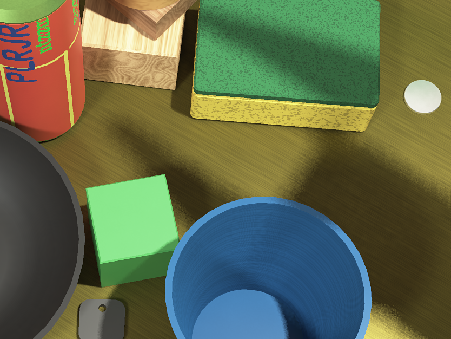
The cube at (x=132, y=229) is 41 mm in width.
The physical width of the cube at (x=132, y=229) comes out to 41 mm.
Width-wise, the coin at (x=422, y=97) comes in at 20 mm.
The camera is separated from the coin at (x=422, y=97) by 626 mm.
